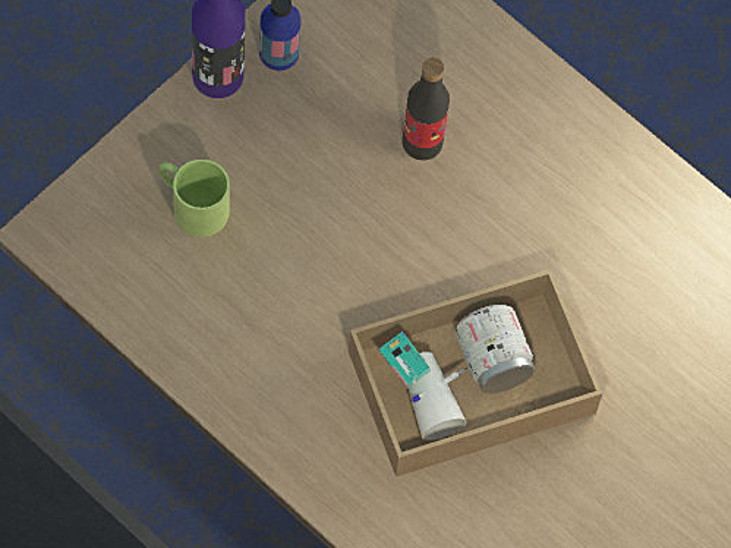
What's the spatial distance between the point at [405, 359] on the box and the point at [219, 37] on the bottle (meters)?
0.53 metres.
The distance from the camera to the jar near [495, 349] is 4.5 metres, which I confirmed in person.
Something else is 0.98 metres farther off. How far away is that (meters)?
5.48 metres.
